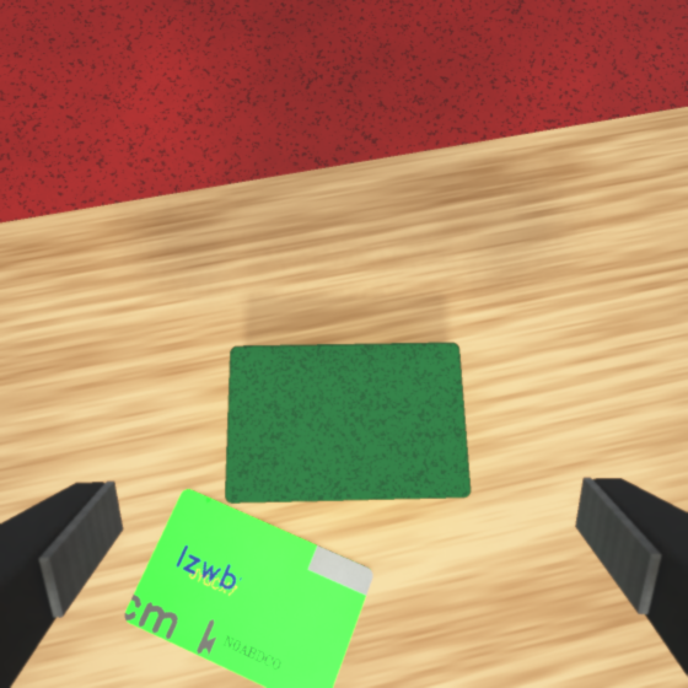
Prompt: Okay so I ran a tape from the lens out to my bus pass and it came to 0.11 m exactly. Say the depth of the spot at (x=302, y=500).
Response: 0.161 m.

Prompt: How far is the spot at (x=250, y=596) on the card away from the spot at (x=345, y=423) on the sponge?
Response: 0.082 m.

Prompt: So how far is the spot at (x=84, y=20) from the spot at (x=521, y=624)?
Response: 0.359 m.

